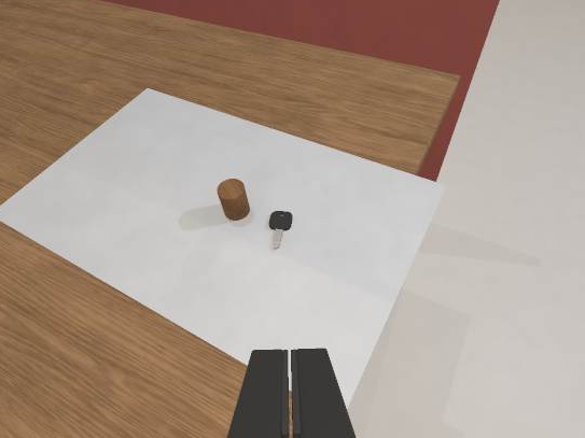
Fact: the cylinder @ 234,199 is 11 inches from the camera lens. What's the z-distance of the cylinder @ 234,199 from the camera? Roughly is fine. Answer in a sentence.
The depth of the cylinder @ 234,199 is 11 inches.
